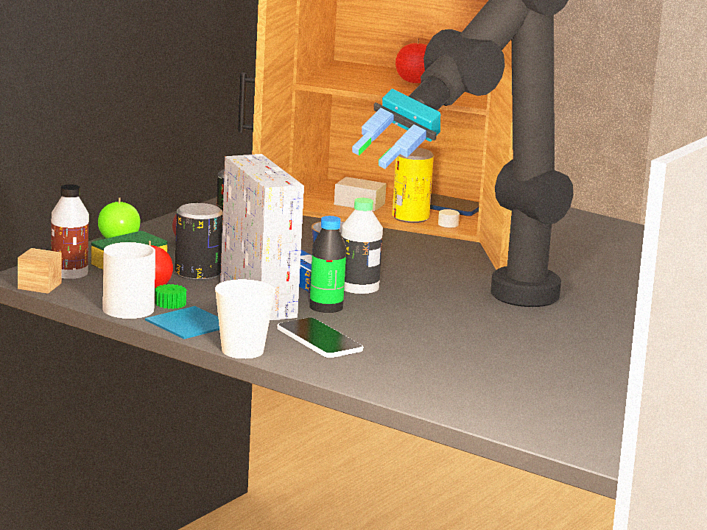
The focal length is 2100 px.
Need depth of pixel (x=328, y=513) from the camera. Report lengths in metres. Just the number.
4.42
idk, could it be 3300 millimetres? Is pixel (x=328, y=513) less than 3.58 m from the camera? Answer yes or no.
No.
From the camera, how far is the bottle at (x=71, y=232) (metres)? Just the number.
3.31
